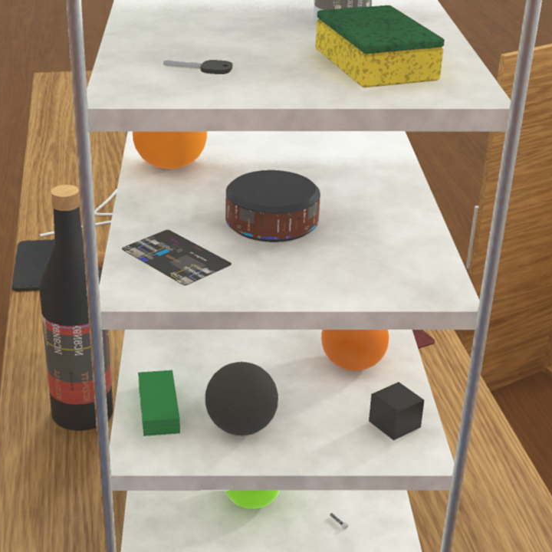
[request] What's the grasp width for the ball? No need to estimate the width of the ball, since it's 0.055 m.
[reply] 0.055 m.
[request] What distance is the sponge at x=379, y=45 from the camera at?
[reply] 0.624 m.
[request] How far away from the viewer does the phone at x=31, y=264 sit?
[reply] 1.329 m.
